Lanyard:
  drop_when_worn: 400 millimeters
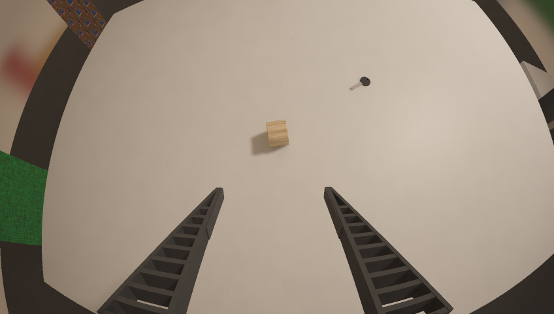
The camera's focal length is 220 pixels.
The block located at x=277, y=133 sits 344 millimeters from the camera.
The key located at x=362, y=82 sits 397 millimeters from the camera.
